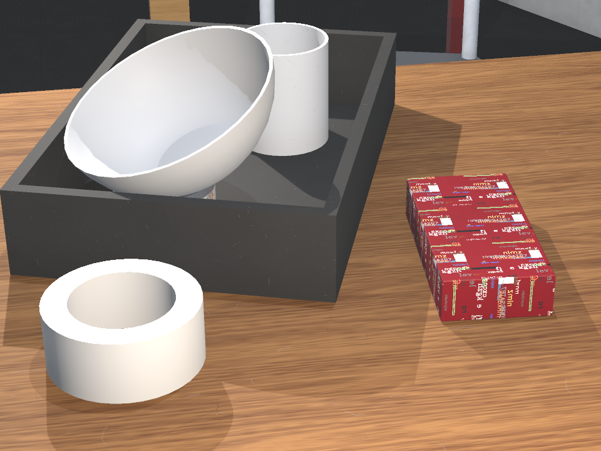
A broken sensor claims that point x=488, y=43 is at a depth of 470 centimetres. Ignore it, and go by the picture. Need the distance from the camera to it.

about 391.2 centimetres

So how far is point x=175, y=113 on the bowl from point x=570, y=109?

about 41.2 centimetres

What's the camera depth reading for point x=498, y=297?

about 102.2 centimetres

